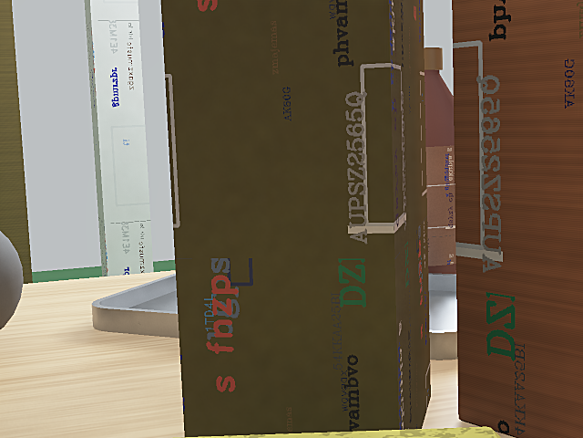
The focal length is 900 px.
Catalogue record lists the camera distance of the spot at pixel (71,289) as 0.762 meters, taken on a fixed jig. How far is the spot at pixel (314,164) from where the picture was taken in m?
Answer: 0.321
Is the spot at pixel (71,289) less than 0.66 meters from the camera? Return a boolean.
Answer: false
